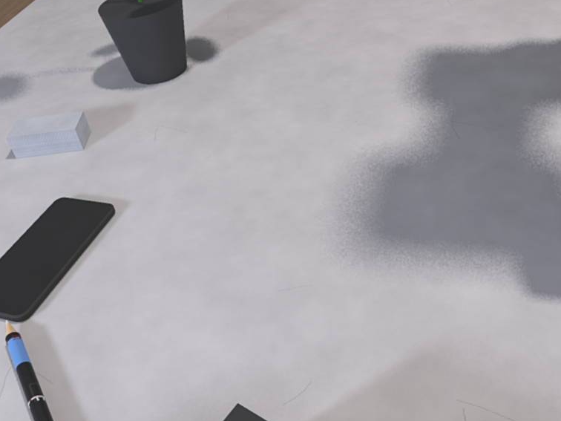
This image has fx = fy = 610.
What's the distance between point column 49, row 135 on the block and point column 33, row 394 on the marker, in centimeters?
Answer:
34.3 cm
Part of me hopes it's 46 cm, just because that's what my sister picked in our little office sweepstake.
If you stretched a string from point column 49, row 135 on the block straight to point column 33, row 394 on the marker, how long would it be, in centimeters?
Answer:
34.3 cm
